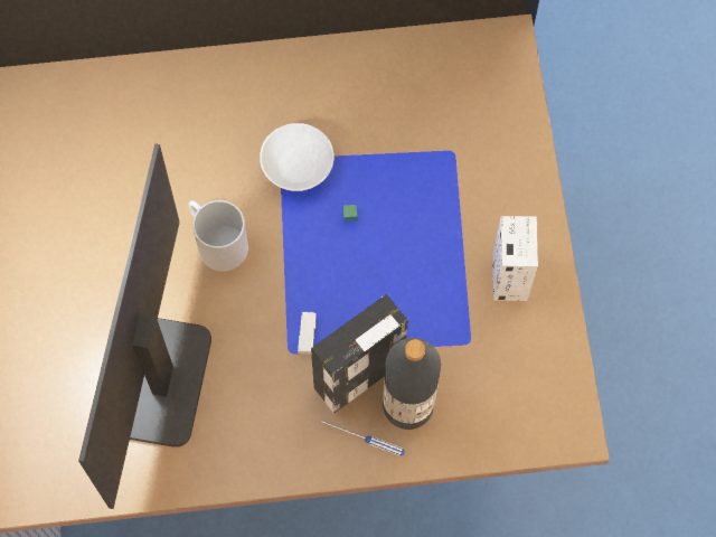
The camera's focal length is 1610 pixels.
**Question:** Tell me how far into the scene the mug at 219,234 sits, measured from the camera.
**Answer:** 2.87 m

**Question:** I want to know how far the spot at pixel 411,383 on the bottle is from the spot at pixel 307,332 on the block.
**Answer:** 0.33 m

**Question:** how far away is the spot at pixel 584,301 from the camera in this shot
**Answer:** 3.74 m

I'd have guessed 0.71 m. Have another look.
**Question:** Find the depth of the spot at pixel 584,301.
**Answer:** 3.74 m

